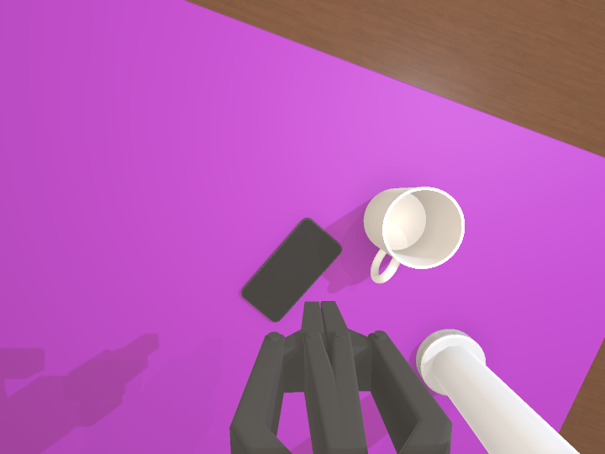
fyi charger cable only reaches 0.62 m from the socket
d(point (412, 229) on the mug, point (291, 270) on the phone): 0.17 m.
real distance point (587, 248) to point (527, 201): 0.11 m.
